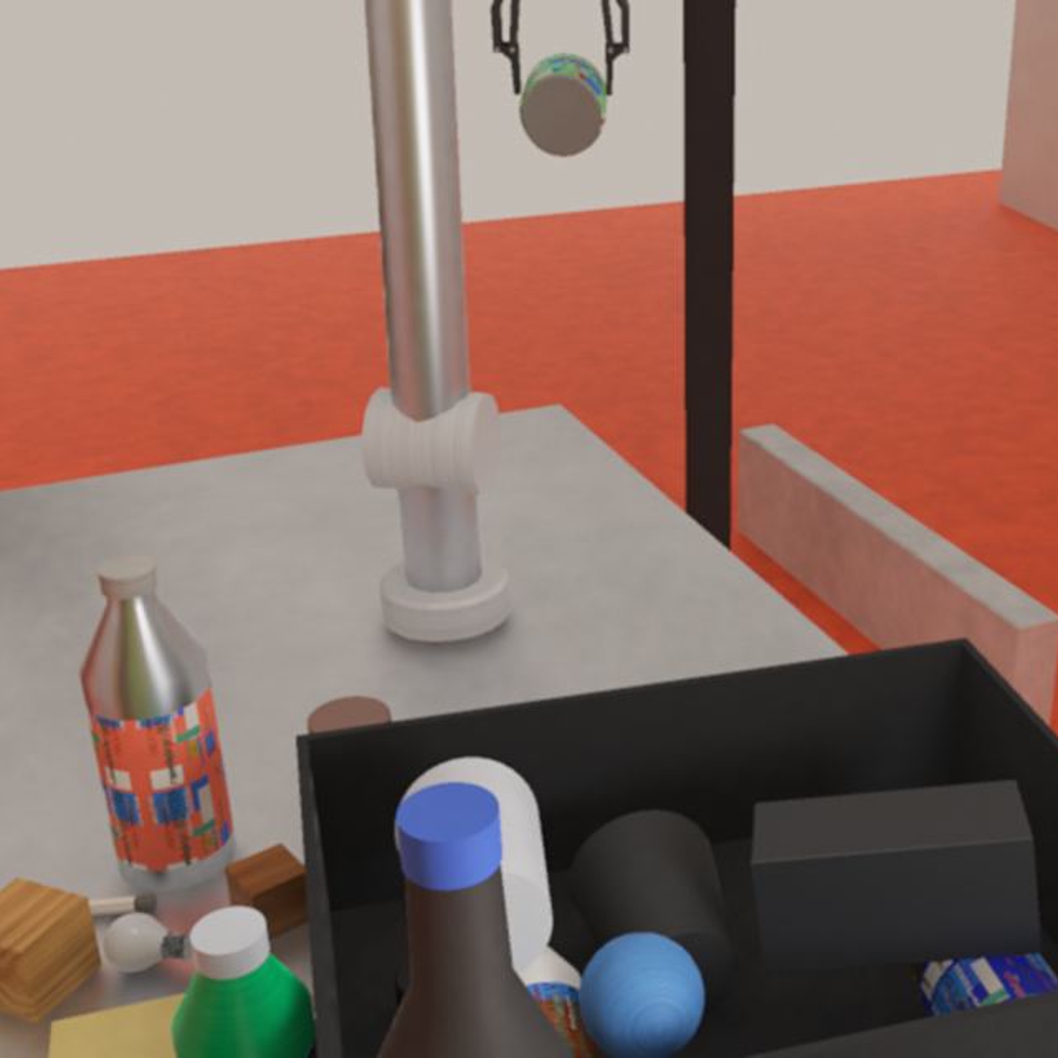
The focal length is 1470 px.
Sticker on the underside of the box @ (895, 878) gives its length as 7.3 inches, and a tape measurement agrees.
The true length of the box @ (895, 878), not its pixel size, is 7.3 inches.
